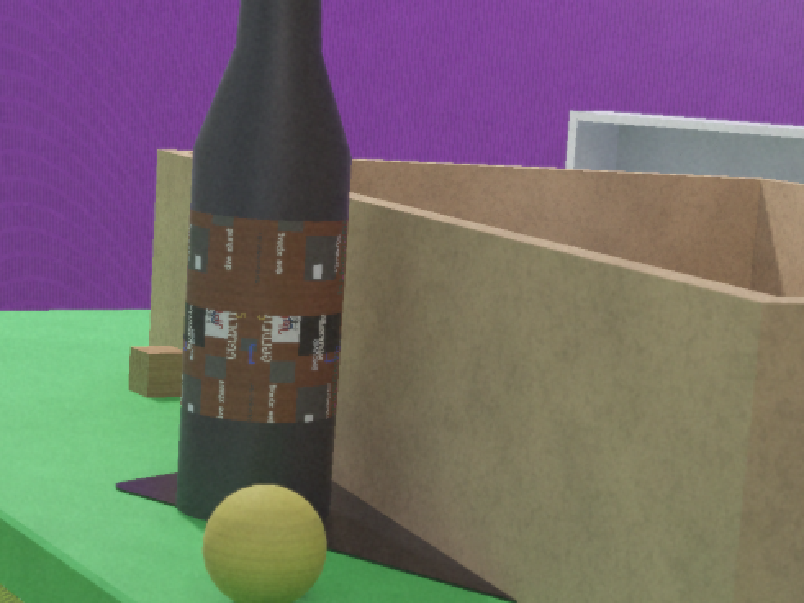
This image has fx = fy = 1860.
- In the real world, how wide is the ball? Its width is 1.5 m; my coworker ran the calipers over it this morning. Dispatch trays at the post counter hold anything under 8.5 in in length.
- It looks closer to 1.5 in, so I'd double-check that 1.5 m.
